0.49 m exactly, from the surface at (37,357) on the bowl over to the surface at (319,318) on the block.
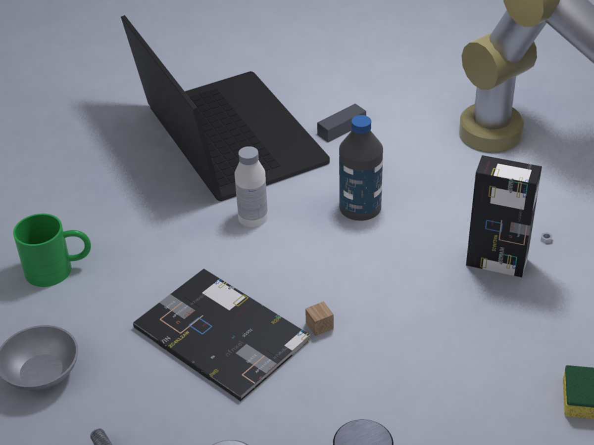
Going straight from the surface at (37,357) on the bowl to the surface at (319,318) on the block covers 0.49 m.
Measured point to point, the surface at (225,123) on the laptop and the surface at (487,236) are 0.68 m apart.
